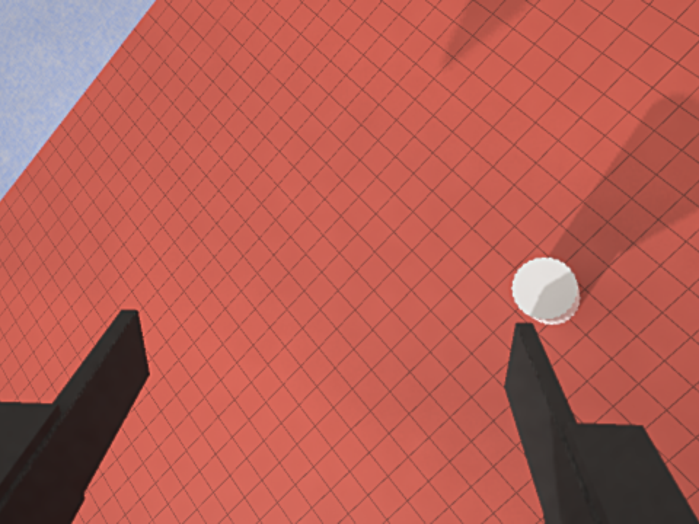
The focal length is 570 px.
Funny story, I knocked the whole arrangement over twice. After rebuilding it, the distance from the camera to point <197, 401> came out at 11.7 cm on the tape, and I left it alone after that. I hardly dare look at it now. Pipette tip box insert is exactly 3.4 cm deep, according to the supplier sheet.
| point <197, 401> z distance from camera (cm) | 11.7 |
